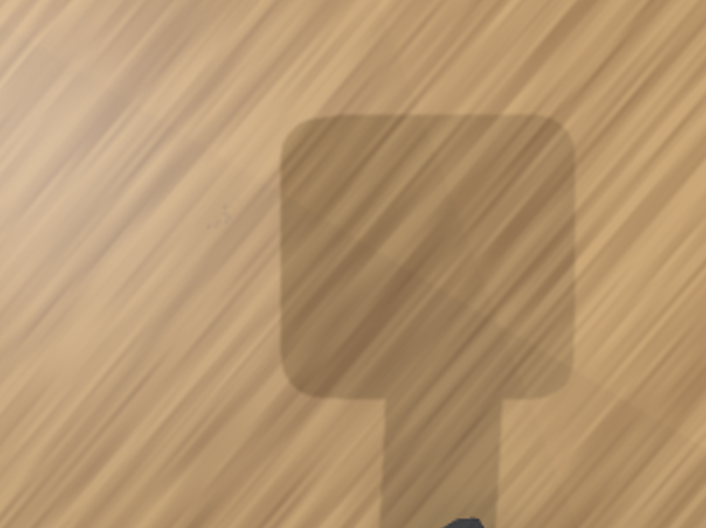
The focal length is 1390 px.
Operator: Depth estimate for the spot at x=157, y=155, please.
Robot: 0.192 metres.
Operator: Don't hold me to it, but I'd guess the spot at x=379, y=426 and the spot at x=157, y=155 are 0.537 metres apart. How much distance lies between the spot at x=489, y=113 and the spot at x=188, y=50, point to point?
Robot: 0.043 metres.
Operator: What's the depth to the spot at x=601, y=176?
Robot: 0.2 metres.
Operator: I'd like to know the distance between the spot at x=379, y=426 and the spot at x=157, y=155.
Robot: 0.05 metres.
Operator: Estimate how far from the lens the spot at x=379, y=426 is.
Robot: 0.198 metres.
